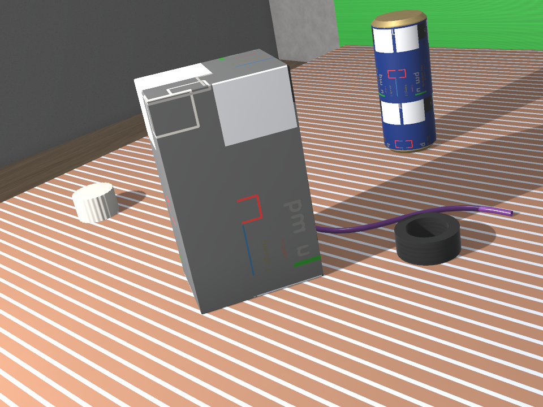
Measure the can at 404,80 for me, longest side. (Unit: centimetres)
That's around 13.8 cm.
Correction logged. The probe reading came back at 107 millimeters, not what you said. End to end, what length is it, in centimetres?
10.7 cm end to end.
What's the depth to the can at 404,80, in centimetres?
It's 52.3 cm away.
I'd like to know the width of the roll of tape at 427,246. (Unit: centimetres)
3.6 cm
